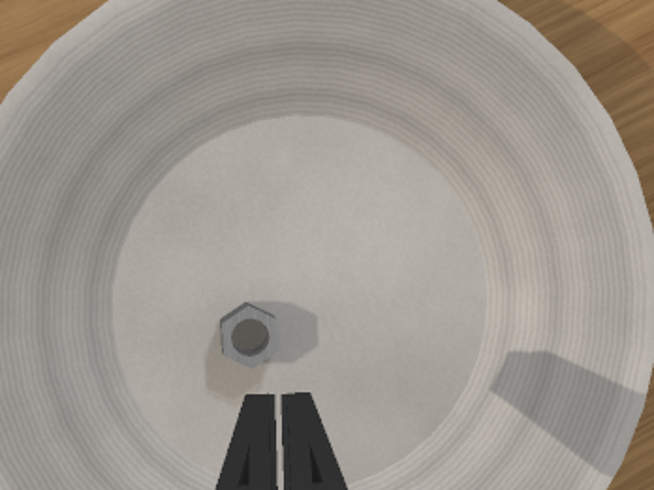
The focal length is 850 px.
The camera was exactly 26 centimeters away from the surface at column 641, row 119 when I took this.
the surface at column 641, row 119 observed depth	26 centimeters.
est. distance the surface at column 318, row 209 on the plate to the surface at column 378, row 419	6.3 centimeters.
